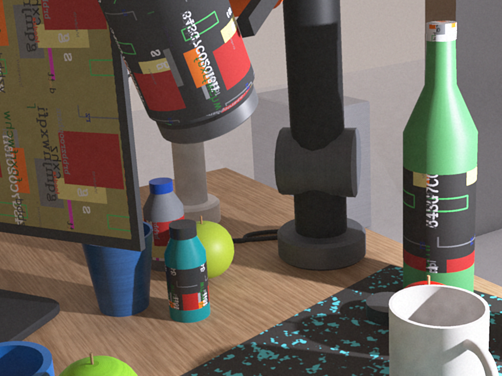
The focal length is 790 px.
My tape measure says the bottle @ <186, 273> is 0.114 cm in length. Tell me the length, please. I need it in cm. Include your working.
0.114 cm can't be right, so I'll go by the picture.
Depth ≈ 86.1 cm
Edges: (181, 219), (190, 322)
Span in pixels = √((190 − 181)² + (322 − 219)²) = 103 px
Real span = depth × span in pixels ÷ focal length = 86.1 × 103 ÷ 790 = 11.2 cm
